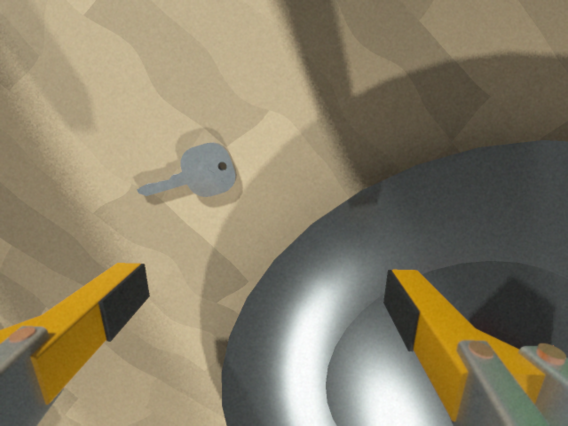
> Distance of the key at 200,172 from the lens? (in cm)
12.3
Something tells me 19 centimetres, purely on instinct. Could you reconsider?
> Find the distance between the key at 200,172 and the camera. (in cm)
12.3
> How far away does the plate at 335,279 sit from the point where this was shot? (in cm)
12.8
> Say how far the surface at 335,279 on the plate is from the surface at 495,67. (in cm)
10.9
